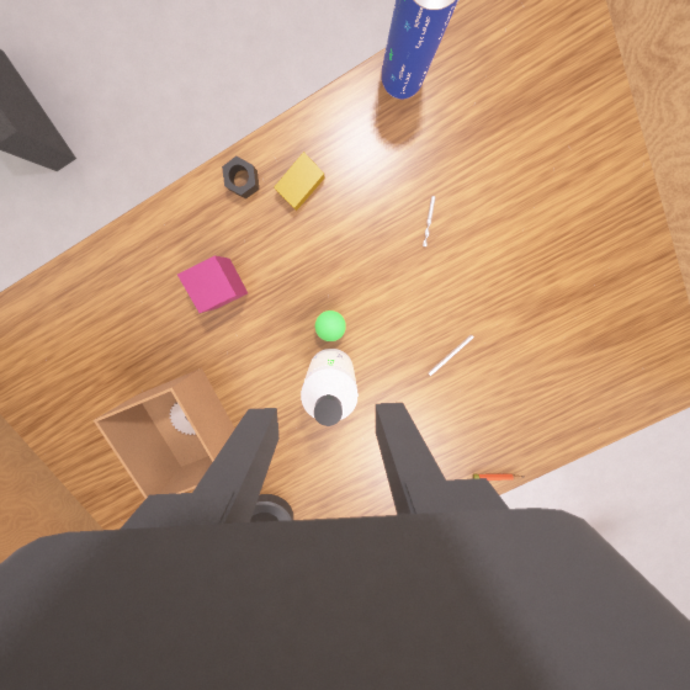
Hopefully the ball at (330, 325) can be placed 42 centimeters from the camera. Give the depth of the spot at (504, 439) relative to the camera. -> 47.7 centimeters
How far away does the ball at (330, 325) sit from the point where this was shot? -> 38.8 centimeters
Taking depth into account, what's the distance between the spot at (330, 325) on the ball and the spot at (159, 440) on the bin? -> 32.3 centimeters
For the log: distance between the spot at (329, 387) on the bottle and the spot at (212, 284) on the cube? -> 19.4 centimeters
